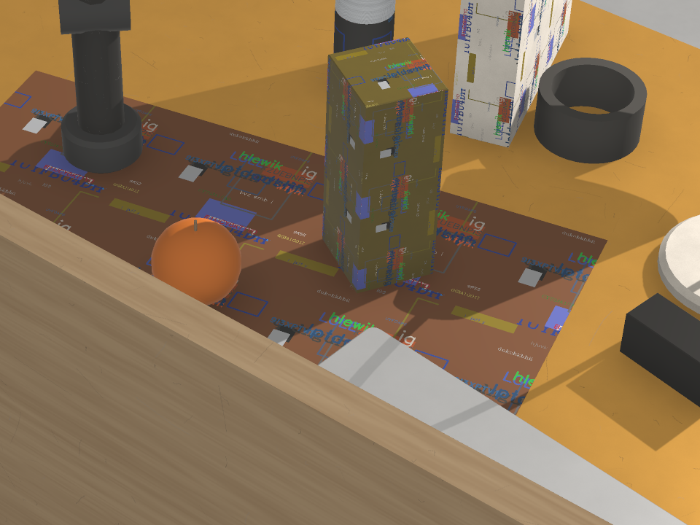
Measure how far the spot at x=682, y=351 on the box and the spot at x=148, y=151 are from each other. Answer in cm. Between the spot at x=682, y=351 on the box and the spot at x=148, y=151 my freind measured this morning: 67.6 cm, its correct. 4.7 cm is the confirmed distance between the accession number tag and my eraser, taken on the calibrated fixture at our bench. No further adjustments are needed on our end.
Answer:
67.6
